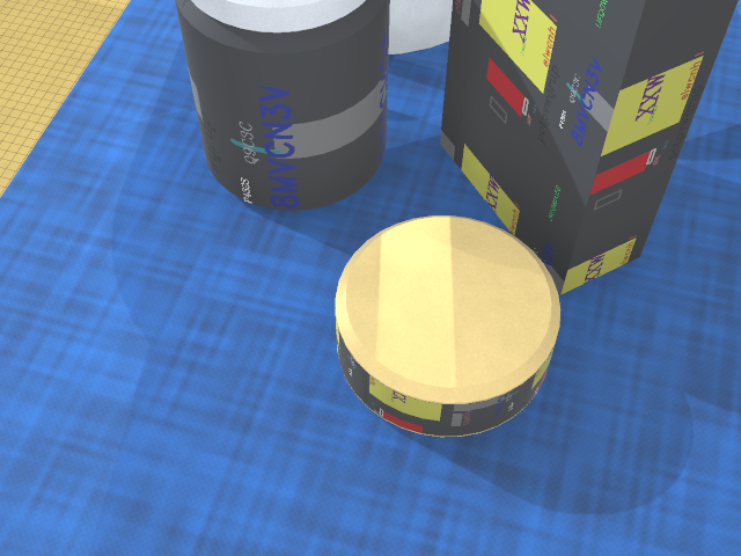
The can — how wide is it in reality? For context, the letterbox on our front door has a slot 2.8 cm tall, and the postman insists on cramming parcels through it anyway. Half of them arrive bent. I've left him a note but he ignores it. approx. 8.3 cm
